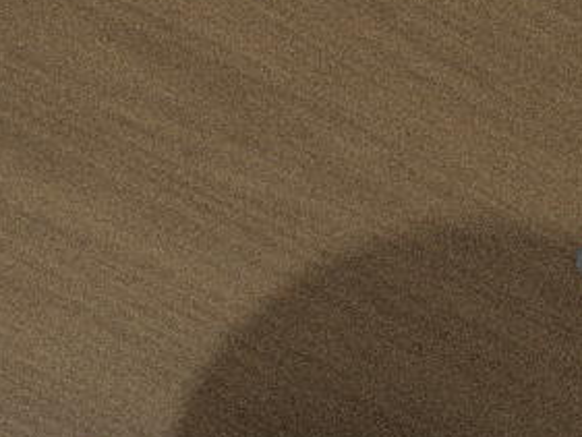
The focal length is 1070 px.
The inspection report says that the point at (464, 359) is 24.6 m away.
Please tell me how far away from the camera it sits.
That 24.6 m doesn't fit this picture. I'd estimate 24.6 centimetres.
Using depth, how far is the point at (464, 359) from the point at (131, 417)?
Approximately 7.8 centimetres.
